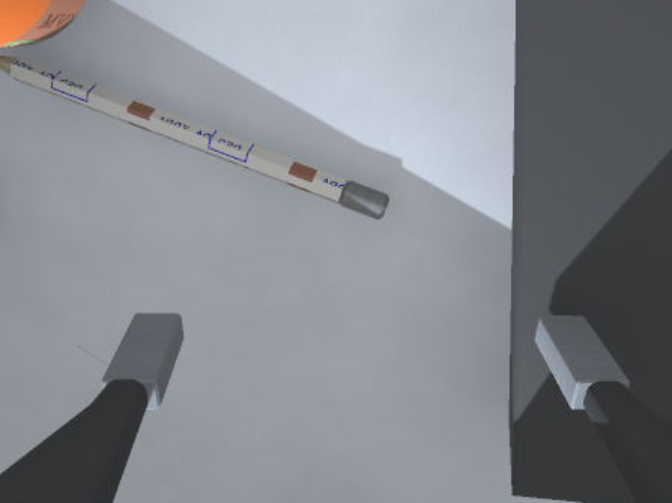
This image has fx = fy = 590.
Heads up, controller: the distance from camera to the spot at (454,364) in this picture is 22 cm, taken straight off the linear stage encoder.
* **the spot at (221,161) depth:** 21.2 cm
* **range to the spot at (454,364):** 22 cm
